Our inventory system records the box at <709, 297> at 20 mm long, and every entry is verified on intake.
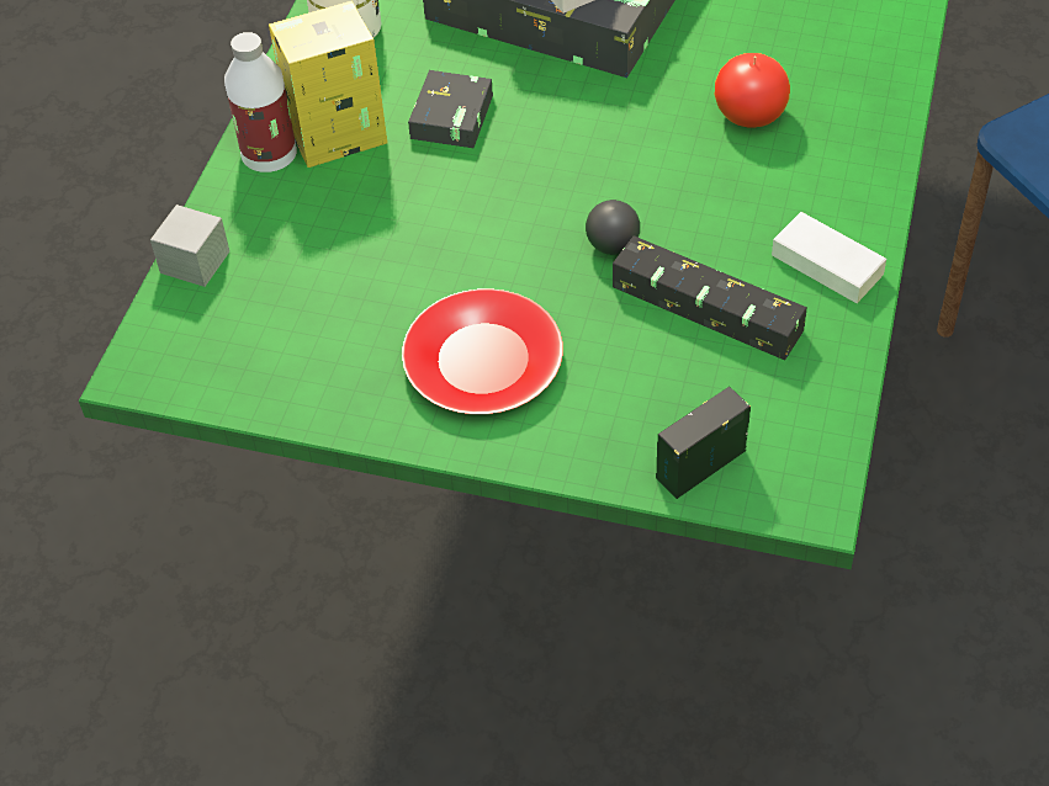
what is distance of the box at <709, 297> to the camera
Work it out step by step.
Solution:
20 mm can't be right, so I'll go by the picture.
Physical size ≈ 20.2 cm
Opposite edges: (616, 257), (800, 335)
Size in pixels = √((800 - 616)² + (335 - 257)²) = 200 px
Focal length ≈ 1740 px
Depth = focal length · physical size / size in pixels = 1740 · 20.2 / 200 = 175.7 cm
